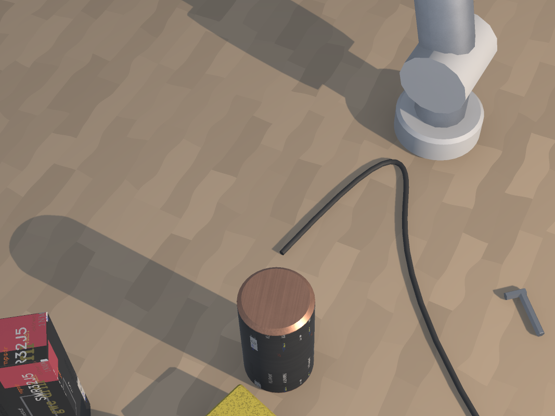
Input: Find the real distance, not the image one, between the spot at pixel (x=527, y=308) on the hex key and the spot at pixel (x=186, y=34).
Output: 0.526 meters
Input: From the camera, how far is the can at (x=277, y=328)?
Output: 0.757 meters
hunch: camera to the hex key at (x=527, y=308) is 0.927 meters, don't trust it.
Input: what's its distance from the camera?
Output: 0.894 meters
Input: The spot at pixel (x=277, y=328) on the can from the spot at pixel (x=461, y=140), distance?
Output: 0.345 meters
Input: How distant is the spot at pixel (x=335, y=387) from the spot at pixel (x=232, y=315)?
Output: 0.124 meters
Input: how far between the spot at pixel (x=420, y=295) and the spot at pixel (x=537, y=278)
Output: 0.121 meters
